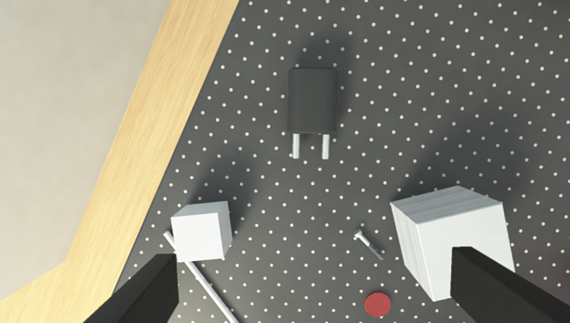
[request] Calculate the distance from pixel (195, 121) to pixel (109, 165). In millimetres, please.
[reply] around 792 mm
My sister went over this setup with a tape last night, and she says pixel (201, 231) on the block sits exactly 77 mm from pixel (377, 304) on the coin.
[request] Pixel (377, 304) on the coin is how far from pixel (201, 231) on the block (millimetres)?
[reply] 77 mm
